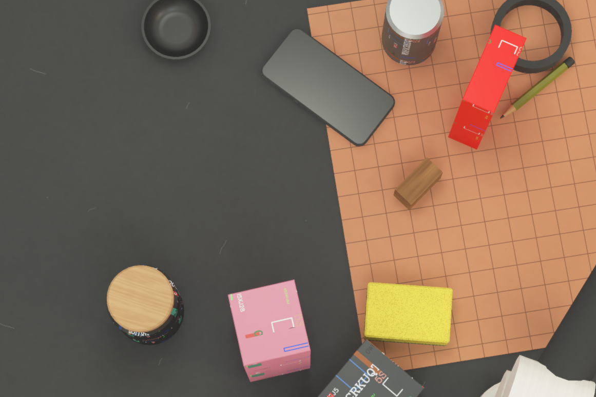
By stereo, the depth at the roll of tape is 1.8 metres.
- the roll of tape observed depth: 1.8 metres.
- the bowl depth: 1.8 metres.
